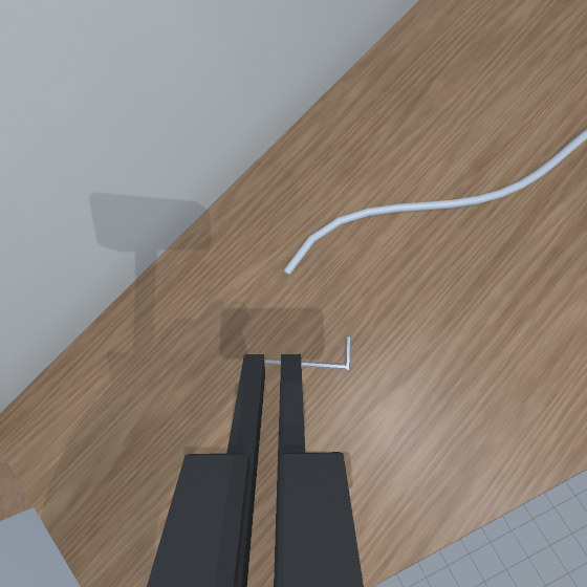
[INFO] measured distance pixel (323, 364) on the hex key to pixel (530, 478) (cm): 14.4
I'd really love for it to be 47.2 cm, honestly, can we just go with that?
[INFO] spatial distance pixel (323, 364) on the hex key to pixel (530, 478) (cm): 14.4
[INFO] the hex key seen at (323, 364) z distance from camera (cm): 22.2
